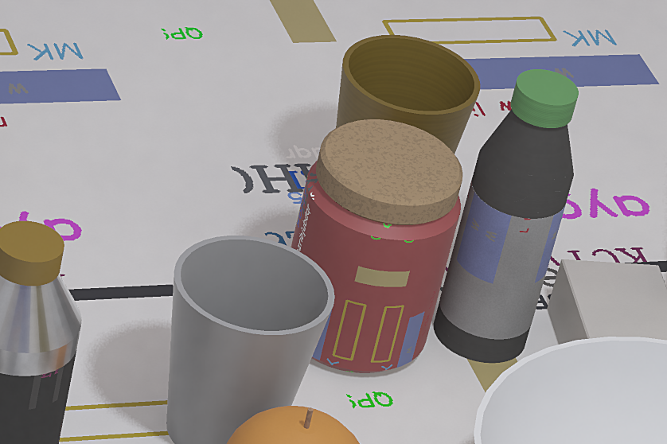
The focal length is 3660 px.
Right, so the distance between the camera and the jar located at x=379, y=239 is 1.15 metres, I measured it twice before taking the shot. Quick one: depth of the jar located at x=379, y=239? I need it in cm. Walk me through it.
Depth: about 115.0 cm (given)
So the depth is 115.0 cm.
